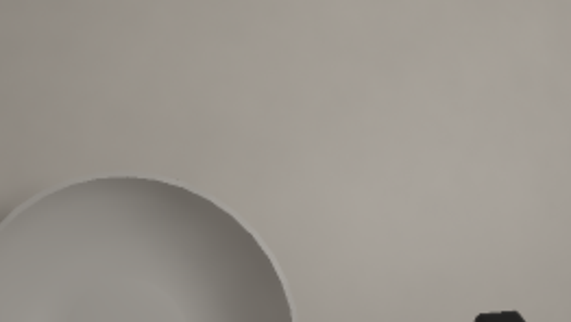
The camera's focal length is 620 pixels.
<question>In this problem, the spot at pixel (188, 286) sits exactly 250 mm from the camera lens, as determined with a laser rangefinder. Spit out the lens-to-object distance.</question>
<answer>250 mm</answer>
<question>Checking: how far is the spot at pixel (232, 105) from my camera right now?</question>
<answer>279 mm</answer>
